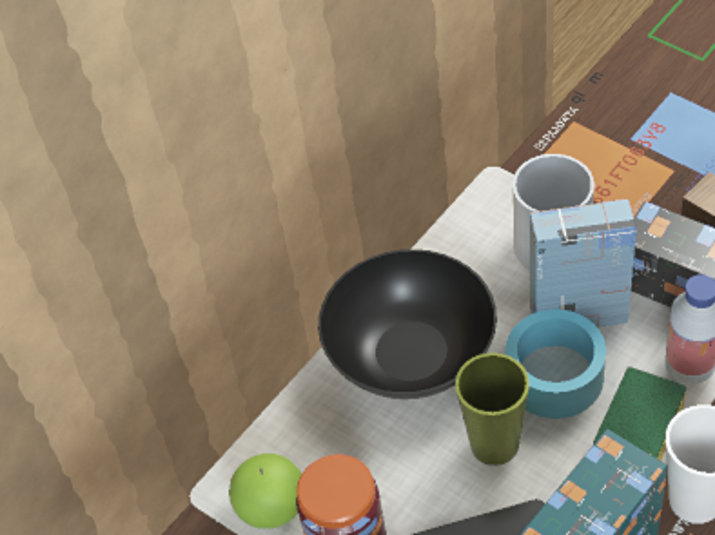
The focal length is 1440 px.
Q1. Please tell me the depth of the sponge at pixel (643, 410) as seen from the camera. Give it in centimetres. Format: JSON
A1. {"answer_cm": 136}

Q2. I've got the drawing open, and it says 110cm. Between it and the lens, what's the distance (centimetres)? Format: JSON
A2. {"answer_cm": 110}

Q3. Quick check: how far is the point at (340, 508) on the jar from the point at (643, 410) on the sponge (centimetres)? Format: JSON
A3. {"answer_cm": 26}

